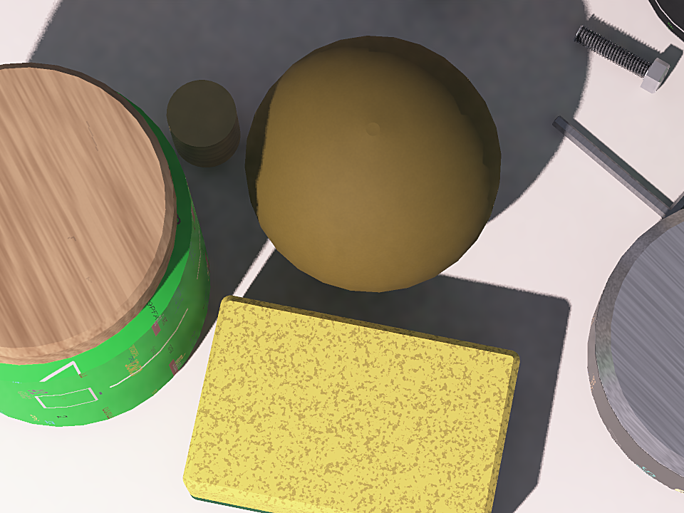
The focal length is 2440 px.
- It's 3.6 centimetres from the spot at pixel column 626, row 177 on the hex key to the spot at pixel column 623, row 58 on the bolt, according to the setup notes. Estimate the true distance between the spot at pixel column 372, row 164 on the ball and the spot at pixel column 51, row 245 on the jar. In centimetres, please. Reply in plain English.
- Between the spot at pixel column 372, row 164 on the ball and the spot at pixel column 51, row 245 on the jar, the distance is 9.1 centimetres.
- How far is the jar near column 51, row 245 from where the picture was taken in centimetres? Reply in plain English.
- In camera coordinates, the jar near column 51, row 245 has a depth of 62.2 centimetres.
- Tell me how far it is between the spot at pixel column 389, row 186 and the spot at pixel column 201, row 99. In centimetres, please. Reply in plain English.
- The 3D distance between the spot at pixel column 389, row 186 and the spot at pixel column 201, row 99 comes to 8.1 centimetres.
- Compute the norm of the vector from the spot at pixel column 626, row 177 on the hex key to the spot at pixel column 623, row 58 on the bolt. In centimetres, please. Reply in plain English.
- The 3D distance between the spot at pixel column 626, row 177 on the hex key and the spot at pixel column 623, row 58 on the bolt comes to 3.6 centimetres.
